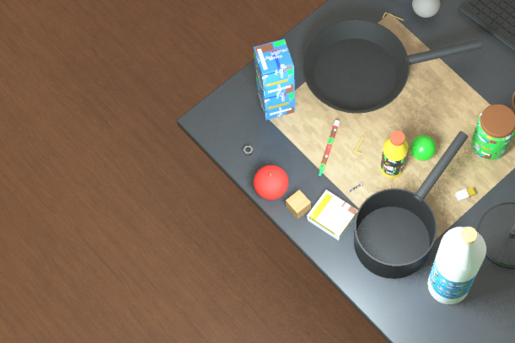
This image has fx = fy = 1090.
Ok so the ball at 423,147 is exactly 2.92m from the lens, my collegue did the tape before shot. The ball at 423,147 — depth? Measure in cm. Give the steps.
Depth ≈ 292.0 cm (given)
Answer: 292.0 cm
